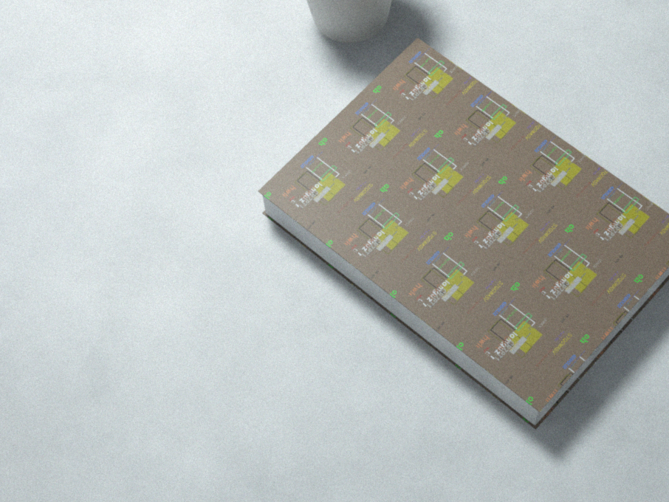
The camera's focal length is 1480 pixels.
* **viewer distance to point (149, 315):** 39.4 inches
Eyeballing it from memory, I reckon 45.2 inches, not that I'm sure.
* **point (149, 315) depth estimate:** 39.4 inches
